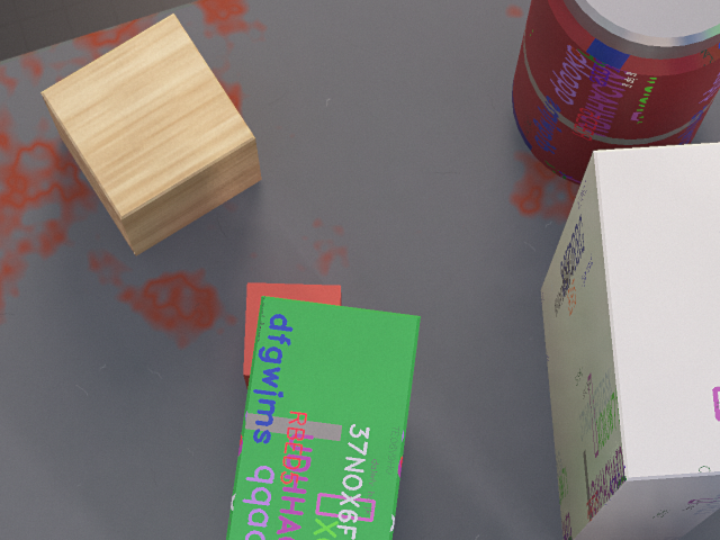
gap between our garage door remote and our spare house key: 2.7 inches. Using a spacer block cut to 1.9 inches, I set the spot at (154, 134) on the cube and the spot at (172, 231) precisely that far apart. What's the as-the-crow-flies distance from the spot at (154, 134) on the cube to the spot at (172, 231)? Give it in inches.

1.9 inches

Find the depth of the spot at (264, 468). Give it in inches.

about 20.8 inches

